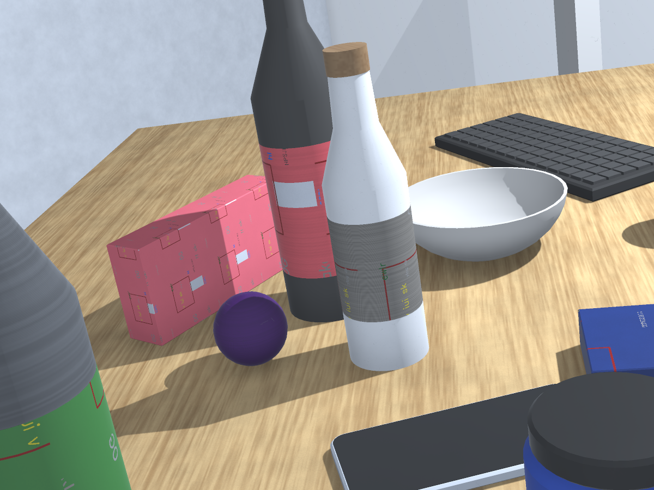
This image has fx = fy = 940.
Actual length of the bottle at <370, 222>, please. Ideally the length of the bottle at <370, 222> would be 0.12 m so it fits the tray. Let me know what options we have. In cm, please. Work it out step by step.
Depth ≈ 65.7 cm
Edges: (345, 43), (390, 370)
Apparent span = sqrt((390 - 345)^2 + (370 - 43)^2) = 330 px
Real span = depth * apparent span / focal length = 65.7 * 330 / 940 = 23.1 cm
